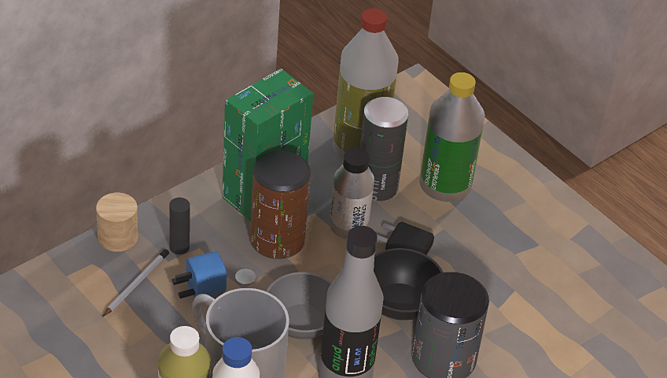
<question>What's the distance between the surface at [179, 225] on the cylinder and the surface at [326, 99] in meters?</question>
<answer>around 1.56 m</answer>
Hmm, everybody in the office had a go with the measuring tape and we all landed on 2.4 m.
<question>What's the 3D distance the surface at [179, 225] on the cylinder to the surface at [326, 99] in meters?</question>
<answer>2.4 m</answer>
